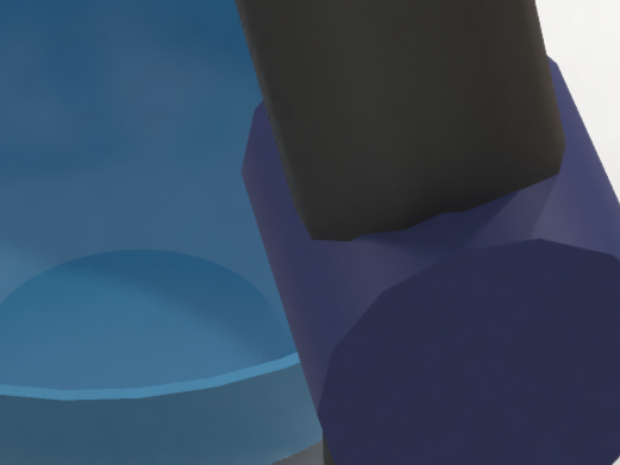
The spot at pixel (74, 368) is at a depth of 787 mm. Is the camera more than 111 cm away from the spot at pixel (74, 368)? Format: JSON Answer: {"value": false}
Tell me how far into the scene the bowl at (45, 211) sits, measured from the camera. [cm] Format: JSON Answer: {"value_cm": 82.5}
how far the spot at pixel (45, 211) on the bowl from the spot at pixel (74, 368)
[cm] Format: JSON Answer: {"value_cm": 5.3}
